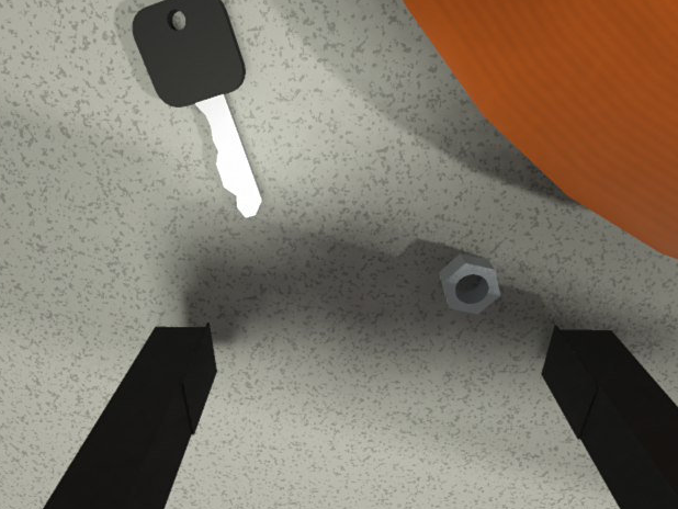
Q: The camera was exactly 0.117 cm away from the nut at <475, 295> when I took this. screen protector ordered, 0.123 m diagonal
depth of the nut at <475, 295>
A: About 0.117 m, going by the photo. Is 0.117 cm a typo?
